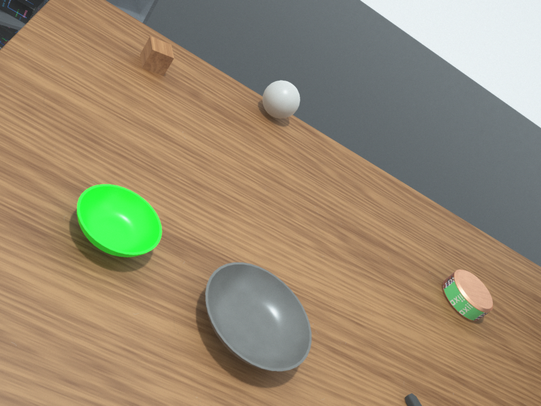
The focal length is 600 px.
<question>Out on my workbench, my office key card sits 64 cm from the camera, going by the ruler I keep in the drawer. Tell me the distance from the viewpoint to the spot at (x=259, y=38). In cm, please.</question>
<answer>336.9</answer>
